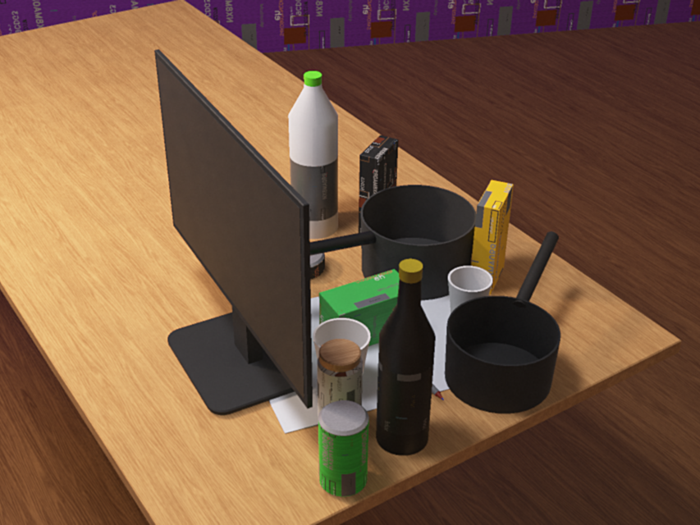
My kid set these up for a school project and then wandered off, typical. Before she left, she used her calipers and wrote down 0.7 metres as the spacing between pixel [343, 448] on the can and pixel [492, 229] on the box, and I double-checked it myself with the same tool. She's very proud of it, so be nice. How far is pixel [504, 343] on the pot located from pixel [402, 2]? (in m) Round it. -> 3.8 metres
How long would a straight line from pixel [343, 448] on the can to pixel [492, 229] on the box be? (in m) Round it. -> 0.7 metres
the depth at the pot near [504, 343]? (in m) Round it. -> 2.1 metres
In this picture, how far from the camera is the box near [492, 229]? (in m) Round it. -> 2.2 metres
